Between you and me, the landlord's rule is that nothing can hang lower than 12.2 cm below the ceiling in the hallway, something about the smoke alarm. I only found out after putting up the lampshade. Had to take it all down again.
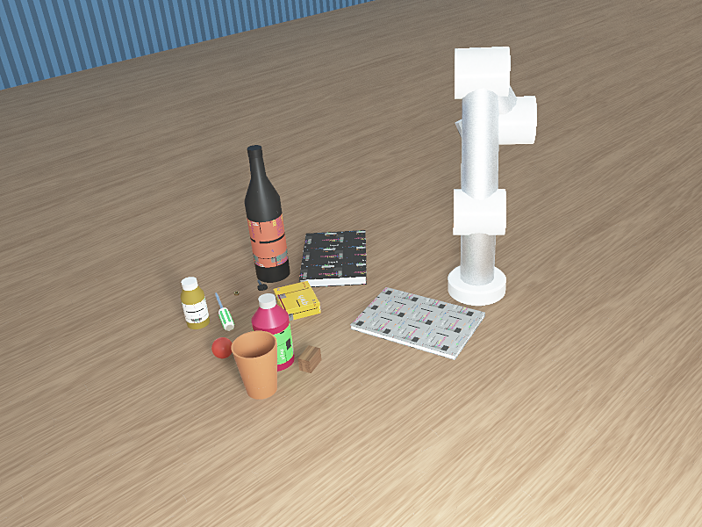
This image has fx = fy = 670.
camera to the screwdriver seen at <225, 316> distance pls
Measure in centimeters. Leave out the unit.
134.5
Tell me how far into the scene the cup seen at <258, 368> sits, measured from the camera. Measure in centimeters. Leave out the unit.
111.3
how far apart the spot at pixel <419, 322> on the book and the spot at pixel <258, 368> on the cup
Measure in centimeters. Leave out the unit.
34.7
